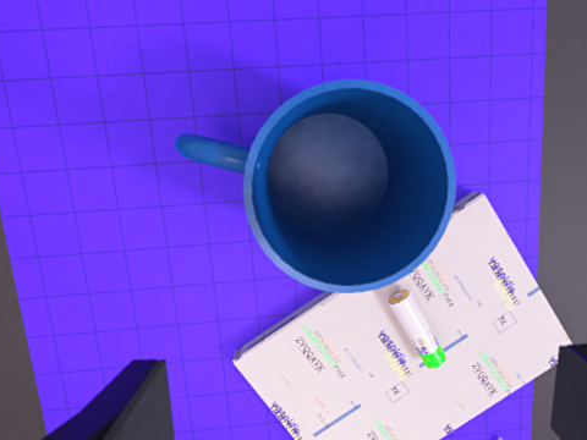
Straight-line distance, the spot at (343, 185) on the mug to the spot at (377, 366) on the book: 11.8 centimetres.
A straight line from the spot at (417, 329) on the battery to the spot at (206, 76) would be 19.4 centimetres long.
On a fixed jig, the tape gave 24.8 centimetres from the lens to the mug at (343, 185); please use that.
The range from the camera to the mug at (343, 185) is 24.8 centimetres.
